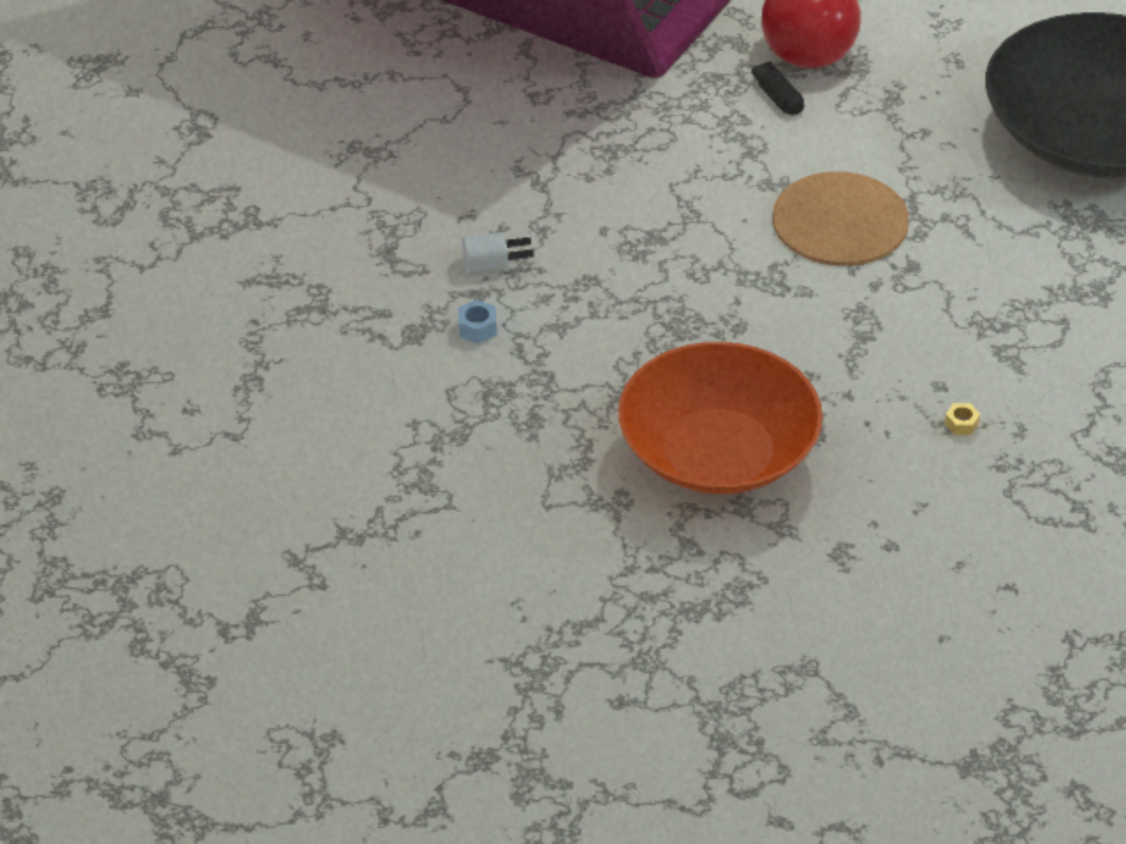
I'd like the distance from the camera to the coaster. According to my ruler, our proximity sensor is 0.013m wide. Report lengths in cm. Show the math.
True size ≈ 9.5 cm
Endpoints: (773, 218), (908, 218)
Size in pixels = 908 − 773 = 135 px
Focal length ≈ 2950 px
Depth = focal length × true size ÷ size in pixels = 2950 × 9.5 ÷ 135 = 207.6 cm
